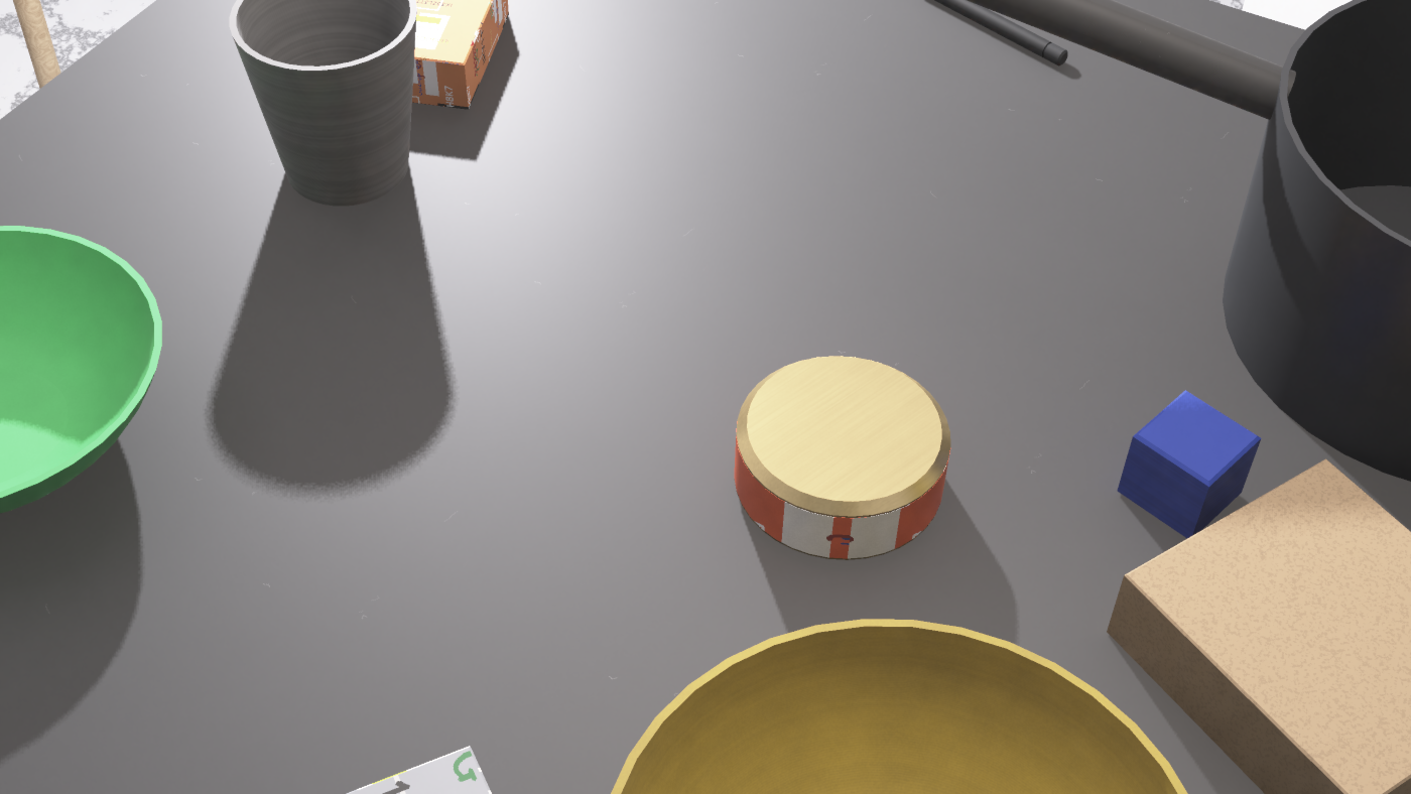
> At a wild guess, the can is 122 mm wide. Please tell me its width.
Around 82 mm.
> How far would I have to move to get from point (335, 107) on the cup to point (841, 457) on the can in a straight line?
Around 279 mm.
